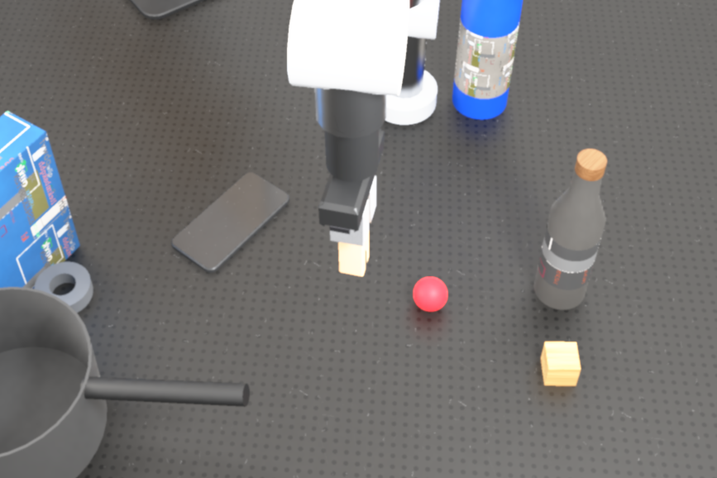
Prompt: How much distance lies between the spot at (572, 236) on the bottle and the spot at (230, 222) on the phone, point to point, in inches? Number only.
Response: 16.9

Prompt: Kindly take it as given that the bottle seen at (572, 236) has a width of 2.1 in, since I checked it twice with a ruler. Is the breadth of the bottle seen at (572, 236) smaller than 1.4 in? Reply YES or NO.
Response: NO

